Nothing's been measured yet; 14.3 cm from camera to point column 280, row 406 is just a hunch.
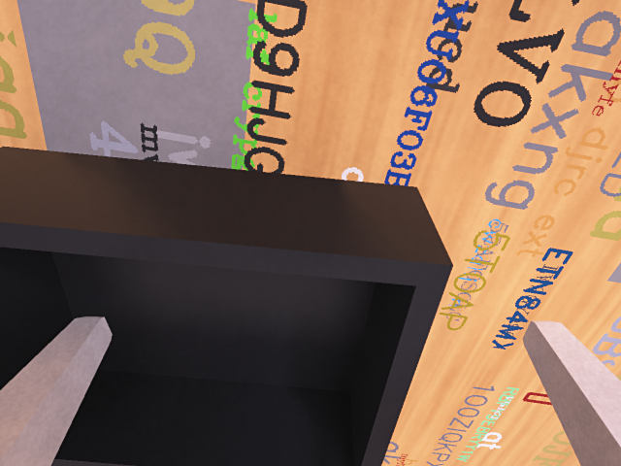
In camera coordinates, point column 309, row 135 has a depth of 11.2 cm.
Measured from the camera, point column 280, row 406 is 16 cm away.
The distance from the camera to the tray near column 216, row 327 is 15 cm.
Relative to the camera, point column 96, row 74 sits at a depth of 10.5 cm.
